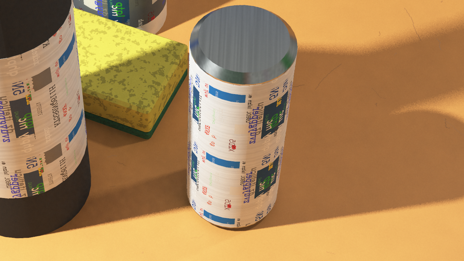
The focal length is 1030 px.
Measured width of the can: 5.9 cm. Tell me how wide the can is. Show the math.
True size ≈ 5.9 cm (from the question)
So the width is 5.9 cm.
